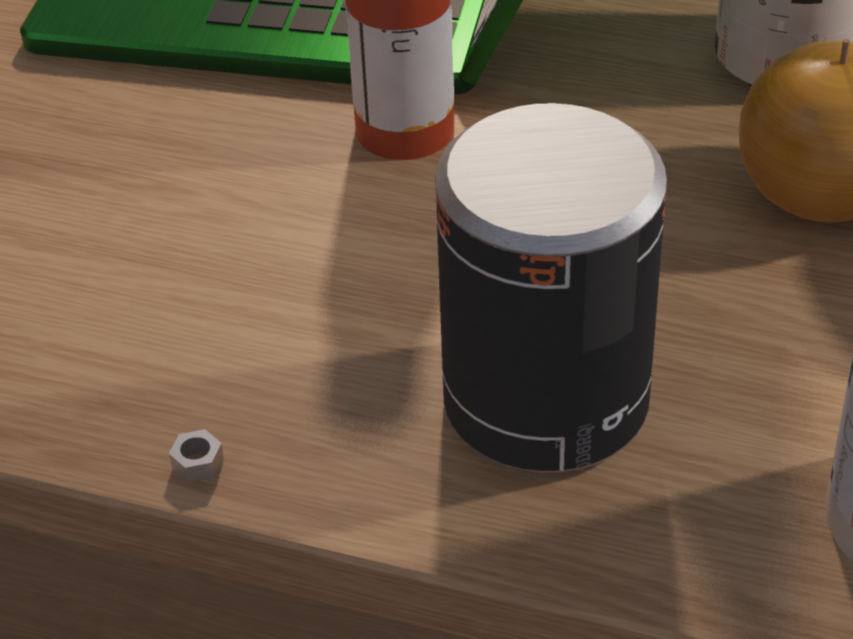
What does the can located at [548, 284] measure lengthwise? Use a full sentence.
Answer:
The longest visible dimension of the can located at [548, 284] is 12.6cm.
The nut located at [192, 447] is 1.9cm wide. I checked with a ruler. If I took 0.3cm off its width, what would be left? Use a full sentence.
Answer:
That comes to 1.6cm.
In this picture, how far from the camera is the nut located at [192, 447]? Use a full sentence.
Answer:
Along the camera's viewing axis, the nut located at [192, 447] is 69.2cm out.
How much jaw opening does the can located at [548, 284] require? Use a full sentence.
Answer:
The can located at [548, 284] has a width of 7.7cm.
